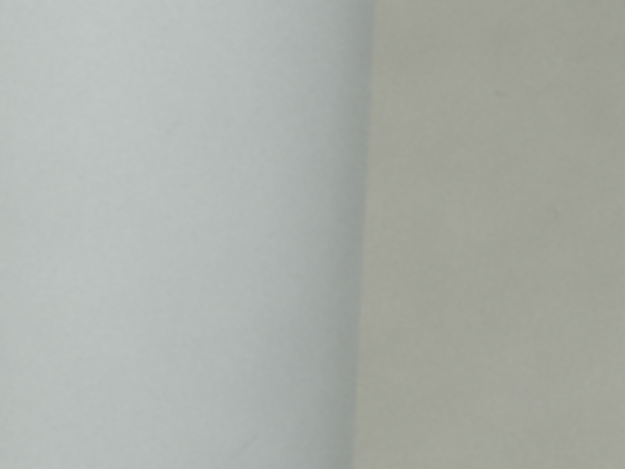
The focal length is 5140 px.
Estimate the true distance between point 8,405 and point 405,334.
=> 72.4 cm.
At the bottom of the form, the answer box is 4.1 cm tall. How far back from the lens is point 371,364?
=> 133.9 cm.
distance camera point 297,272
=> 62.4 cm.
